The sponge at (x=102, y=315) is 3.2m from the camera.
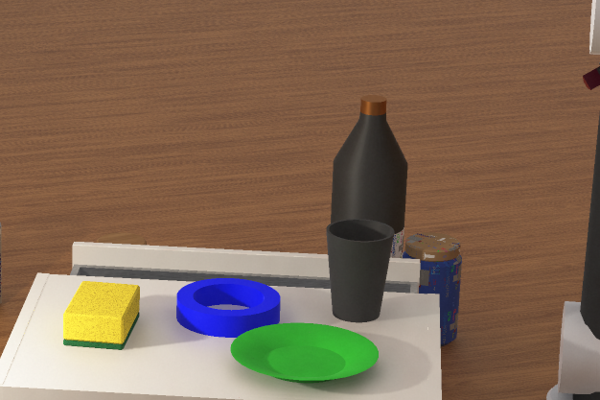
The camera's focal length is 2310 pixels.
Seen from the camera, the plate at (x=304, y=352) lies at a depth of 3.21m.
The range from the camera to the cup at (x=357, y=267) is 3.29m.
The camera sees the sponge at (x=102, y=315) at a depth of 3.2m.
